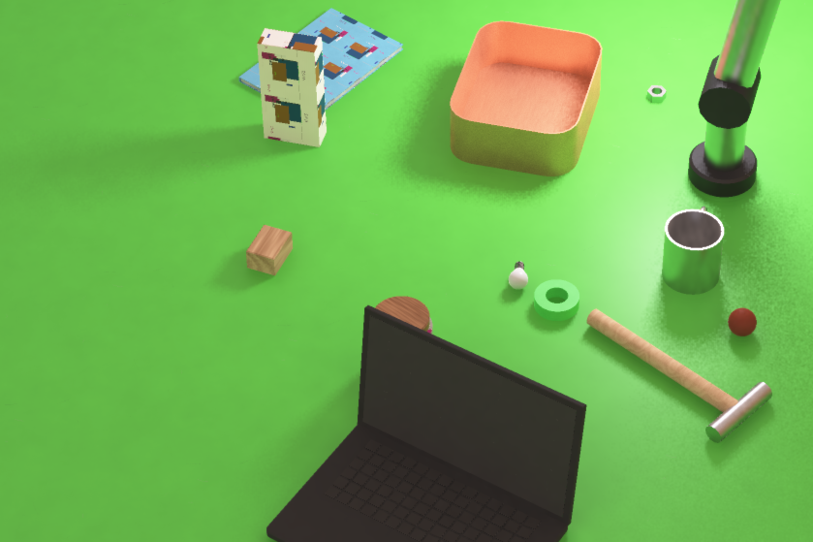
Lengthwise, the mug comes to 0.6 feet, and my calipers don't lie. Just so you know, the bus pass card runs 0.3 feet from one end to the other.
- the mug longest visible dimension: 0.6 feet.
